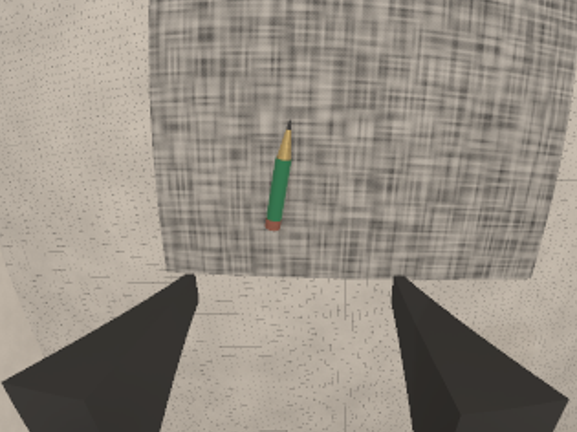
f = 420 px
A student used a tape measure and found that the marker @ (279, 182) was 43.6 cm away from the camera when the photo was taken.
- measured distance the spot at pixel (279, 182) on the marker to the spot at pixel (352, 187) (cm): 8.2
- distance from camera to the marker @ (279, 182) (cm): 43.6
